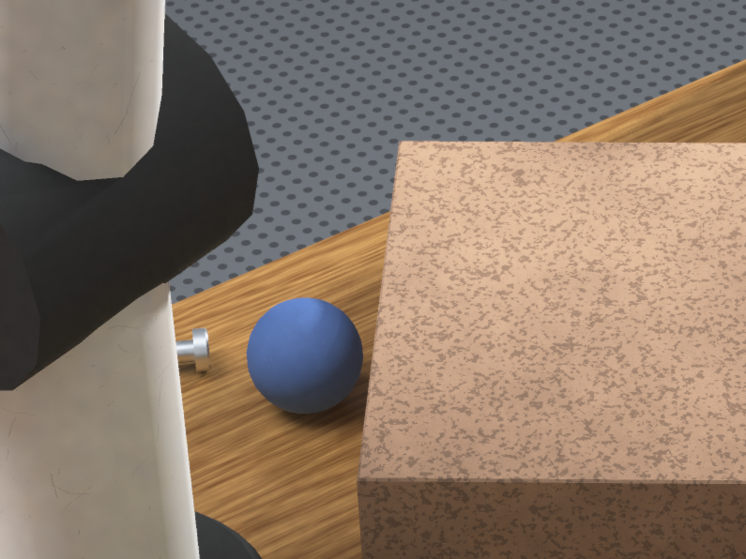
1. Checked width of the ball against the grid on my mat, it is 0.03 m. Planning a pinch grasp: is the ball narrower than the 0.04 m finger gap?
yep
